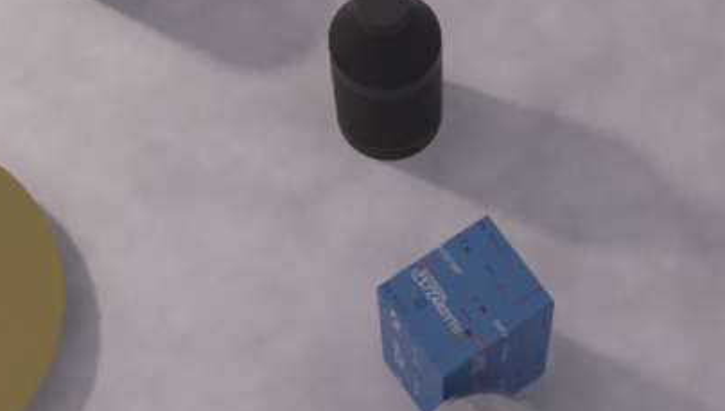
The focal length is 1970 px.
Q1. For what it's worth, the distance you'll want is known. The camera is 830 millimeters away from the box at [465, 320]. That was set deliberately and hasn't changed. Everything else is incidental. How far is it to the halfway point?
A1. 415 millimeters

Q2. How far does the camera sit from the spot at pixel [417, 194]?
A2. 963 millimeters

